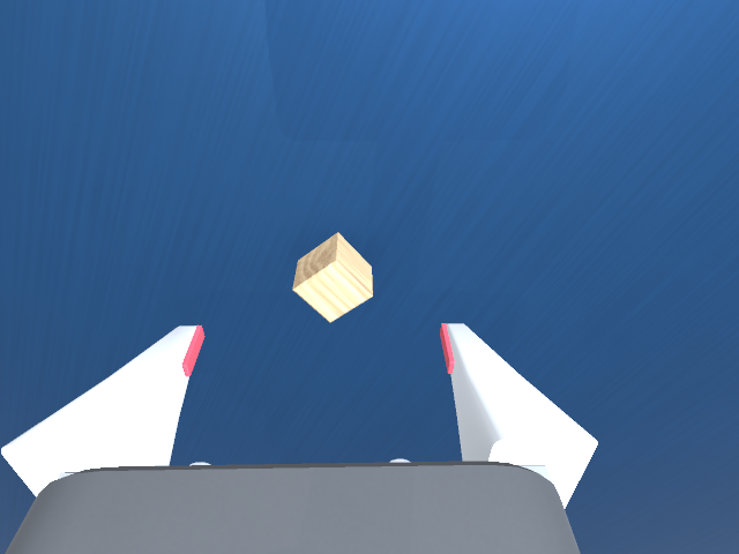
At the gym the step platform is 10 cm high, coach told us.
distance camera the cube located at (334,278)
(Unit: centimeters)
14 cm
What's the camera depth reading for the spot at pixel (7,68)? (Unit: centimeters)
12 cm
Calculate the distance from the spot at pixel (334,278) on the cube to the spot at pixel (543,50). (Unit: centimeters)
8 cm
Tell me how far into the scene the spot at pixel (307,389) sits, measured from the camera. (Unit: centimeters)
19 cm
